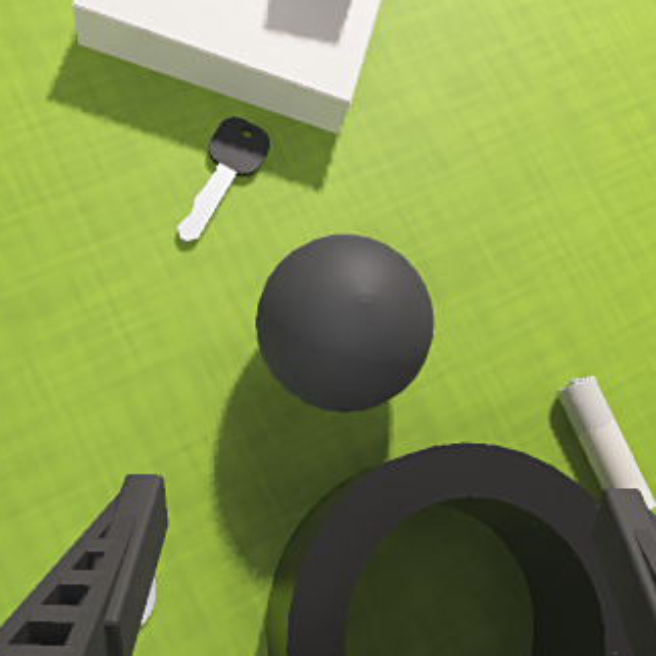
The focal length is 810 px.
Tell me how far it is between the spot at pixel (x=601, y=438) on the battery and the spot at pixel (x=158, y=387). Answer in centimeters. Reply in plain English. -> I get 15.4 centimeters.
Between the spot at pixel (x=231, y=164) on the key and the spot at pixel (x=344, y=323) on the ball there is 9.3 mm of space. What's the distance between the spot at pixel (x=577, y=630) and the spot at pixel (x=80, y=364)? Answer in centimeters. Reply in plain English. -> That's roughly 17.8 centimeters.
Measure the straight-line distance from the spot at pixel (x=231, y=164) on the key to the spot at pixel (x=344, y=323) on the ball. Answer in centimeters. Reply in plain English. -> Roughly 9.3 centimeters. The 9.3 mm figure must have the wrong number or unit.
